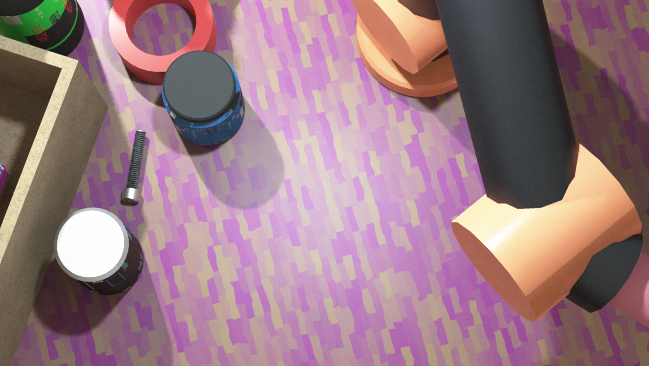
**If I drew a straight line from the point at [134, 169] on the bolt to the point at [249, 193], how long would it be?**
0.12 m

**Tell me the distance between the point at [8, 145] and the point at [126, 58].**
0.16 m

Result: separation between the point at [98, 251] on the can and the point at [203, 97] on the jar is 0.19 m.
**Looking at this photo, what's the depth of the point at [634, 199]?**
1.45 m

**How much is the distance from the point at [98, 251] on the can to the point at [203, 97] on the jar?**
0.19 m

